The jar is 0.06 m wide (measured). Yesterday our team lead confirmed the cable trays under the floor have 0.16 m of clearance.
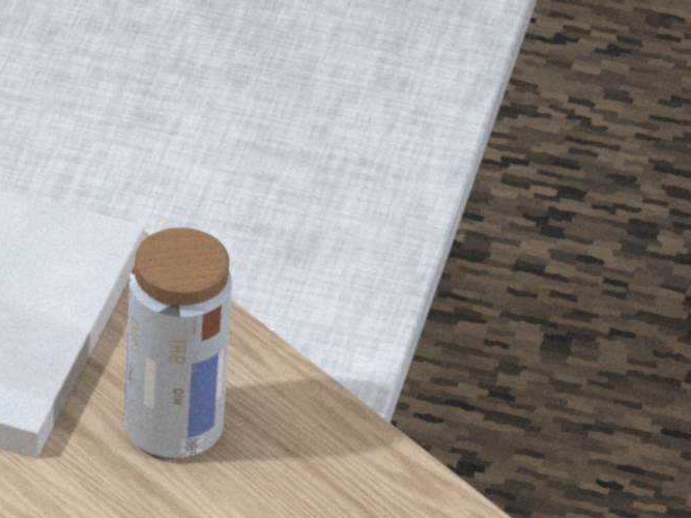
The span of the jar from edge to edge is 0.06 m.
